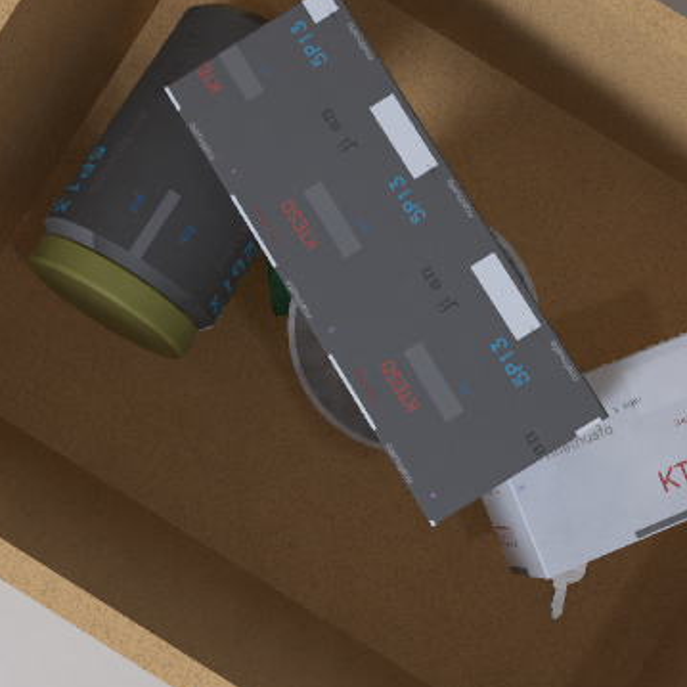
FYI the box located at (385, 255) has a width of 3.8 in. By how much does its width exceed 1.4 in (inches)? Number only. 2.4
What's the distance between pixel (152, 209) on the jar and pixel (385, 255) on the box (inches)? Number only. 6.5
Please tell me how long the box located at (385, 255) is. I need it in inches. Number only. 9.8
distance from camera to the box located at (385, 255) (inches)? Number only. 30
